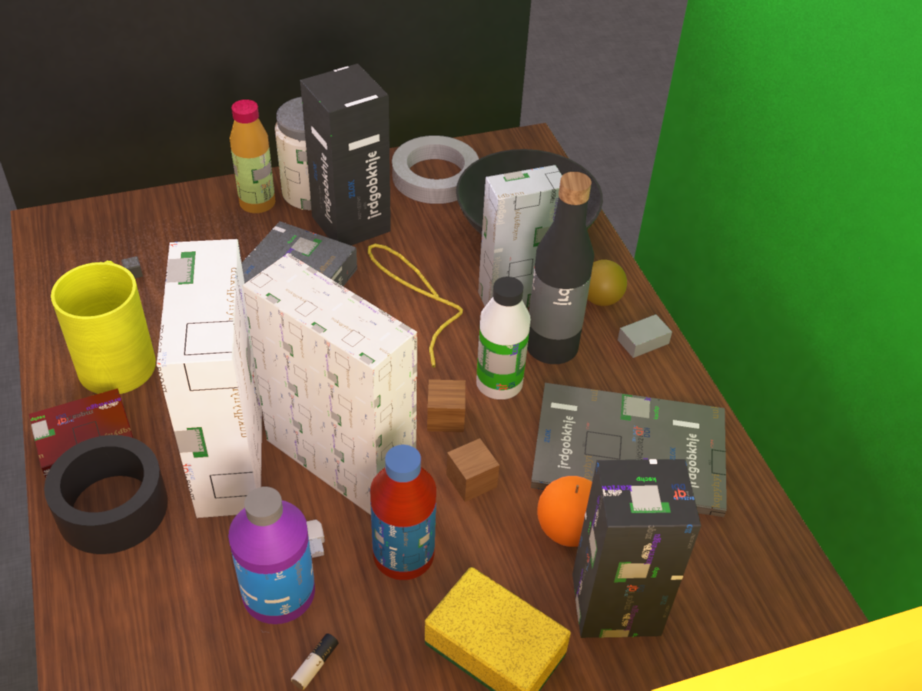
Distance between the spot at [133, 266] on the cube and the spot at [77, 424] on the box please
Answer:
Roughly 24.3 cm
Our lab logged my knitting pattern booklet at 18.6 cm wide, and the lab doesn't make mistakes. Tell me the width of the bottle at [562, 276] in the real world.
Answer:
Roughly 5.8 cm
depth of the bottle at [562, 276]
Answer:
Roughly 106.8 cm
